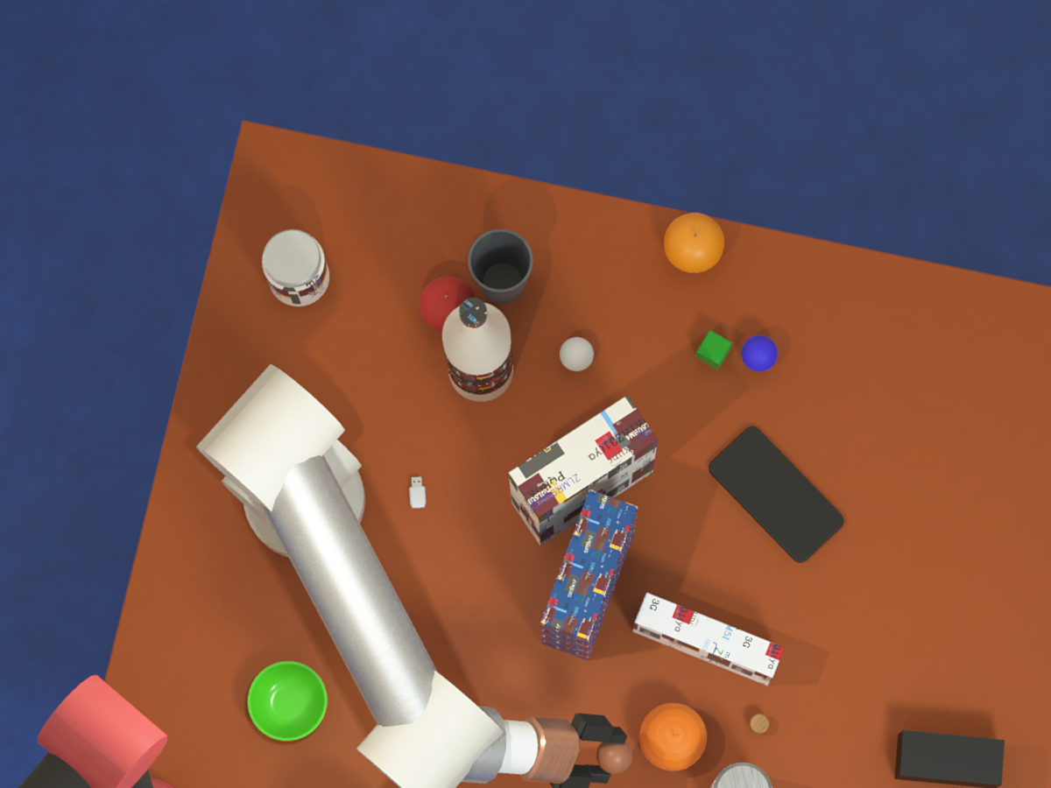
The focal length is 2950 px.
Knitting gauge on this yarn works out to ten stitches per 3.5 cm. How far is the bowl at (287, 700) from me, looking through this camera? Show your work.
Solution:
Physical size ≈ 8.9 cm
Opposite edges: (248, 700), (326, 700)
Size in the image = 326 - 248 = 78 px
Distance = focal length · physical size / size in the image = 2950 · 8.9 / 78 = 336.6 cm
